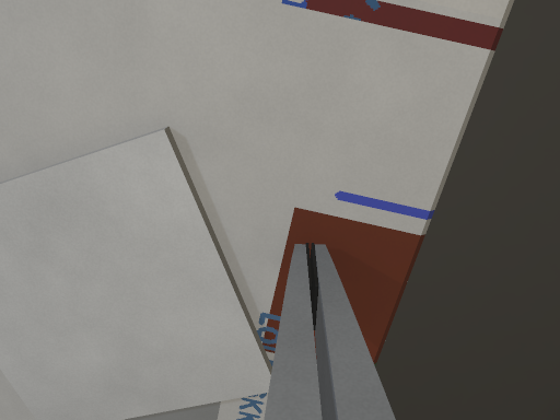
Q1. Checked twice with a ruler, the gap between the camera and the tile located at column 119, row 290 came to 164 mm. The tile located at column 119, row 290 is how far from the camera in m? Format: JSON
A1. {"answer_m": 0.164}

